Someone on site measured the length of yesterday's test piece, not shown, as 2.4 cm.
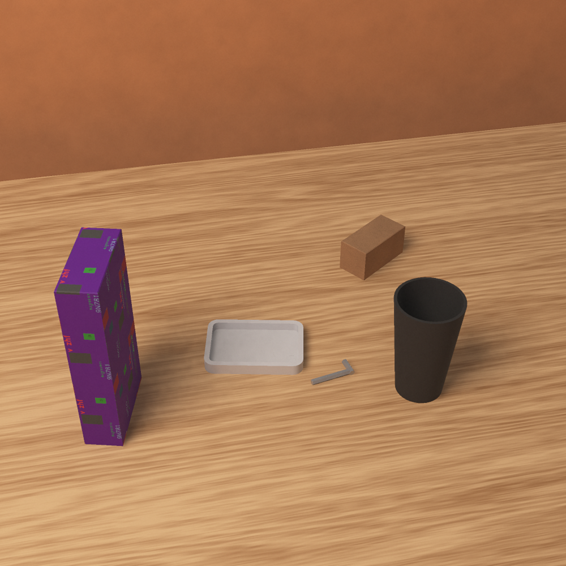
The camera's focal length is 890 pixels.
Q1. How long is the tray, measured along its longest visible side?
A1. roughly 10.1 cm

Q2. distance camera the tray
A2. roughly 93.9 cm

